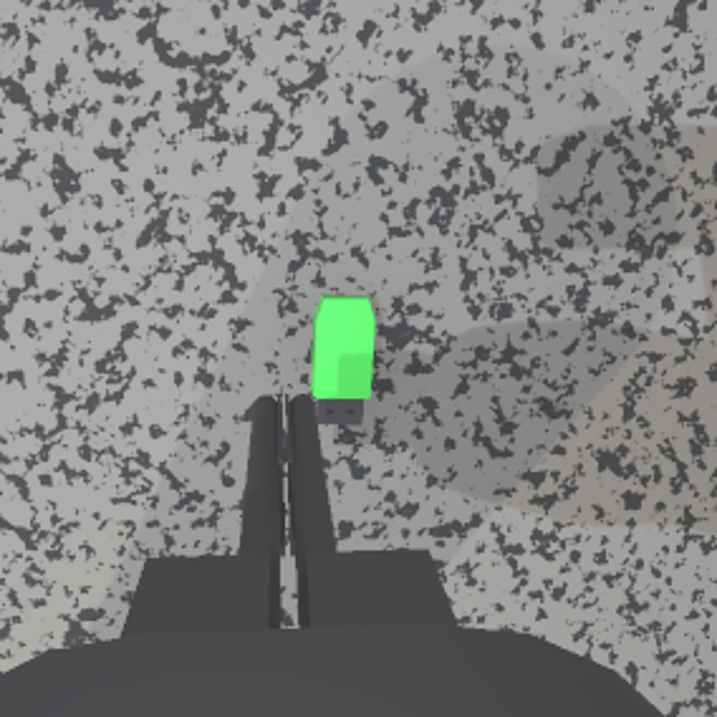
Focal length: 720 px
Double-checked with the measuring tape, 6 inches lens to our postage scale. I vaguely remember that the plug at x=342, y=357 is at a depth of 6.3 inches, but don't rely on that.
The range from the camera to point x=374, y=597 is 3.3 inches.
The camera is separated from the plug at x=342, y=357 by 8.4 inches.
